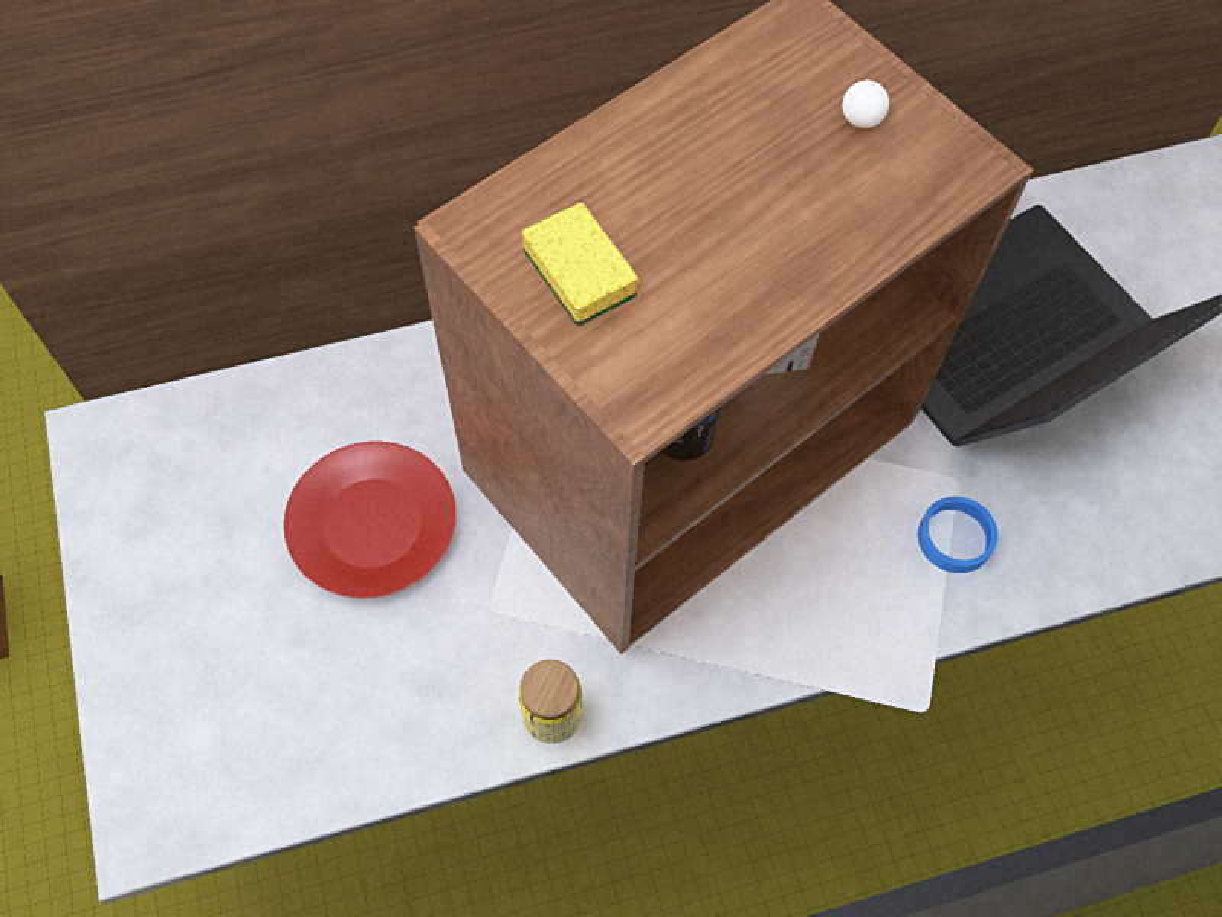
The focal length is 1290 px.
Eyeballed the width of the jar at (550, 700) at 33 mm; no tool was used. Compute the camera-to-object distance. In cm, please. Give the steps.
Physical size: about 6.5 cm
Edge pixels: (520, 701), (581, 701)
Size in pixels = 581 - 520 = 61 px
Depth = focal length * physical size / size in pixels = 1290 * 6.5 / 61 = 137.5 cm
